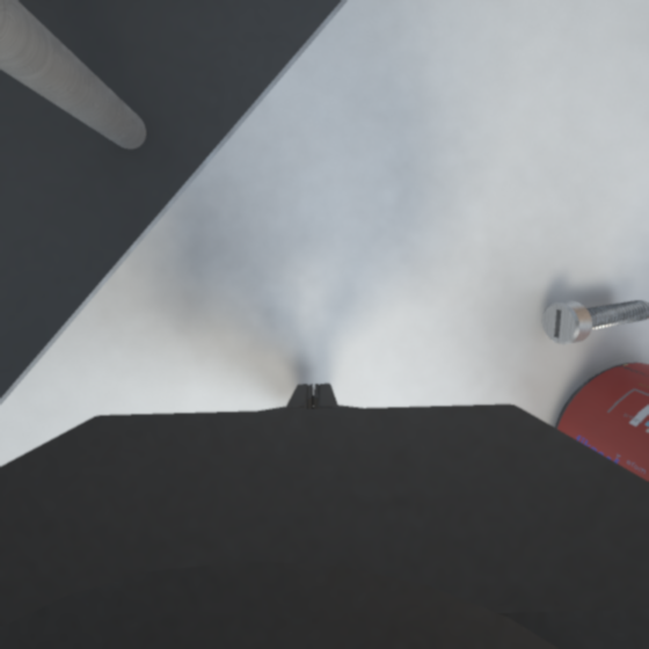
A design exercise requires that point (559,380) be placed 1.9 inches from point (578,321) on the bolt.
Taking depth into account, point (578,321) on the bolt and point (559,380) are 1.7 inches apart.
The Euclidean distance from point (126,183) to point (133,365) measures 36.7 inches.
